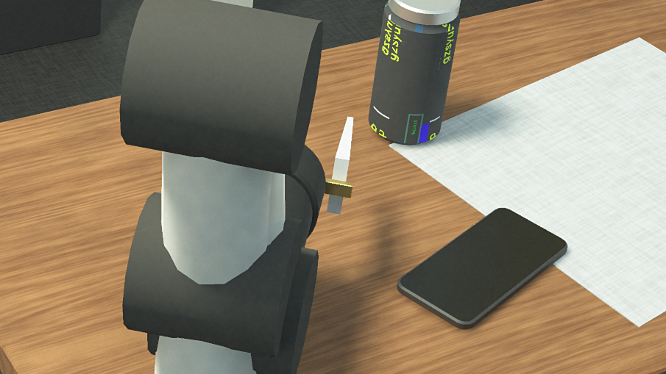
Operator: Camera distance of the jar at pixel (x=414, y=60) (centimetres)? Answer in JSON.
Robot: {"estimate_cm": 143.1}
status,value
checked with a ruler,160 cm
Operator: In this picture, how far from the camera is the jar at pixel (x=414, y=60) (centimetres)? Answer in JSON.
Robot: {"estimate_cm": 160}
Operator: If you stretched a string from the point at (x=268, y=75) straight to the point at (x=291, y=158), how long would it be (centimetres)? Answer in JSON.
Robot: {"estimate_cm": 5.5}
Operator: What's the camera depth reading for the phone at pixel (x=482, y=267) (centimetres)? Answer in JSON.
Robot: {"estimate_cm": 150.5}
